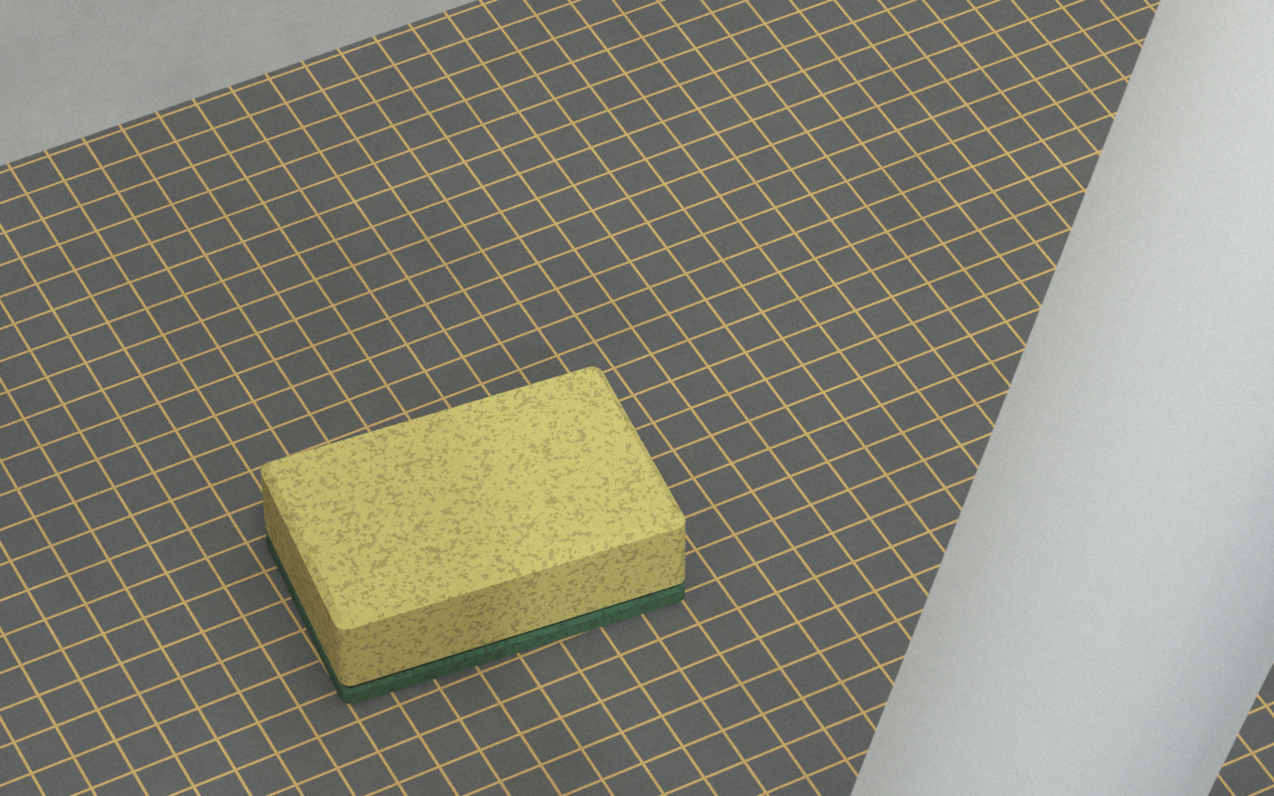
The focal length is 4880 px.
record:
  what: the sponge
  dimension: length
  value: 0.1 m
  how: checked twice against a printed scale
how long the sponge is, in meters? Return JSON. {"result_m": 0.1}
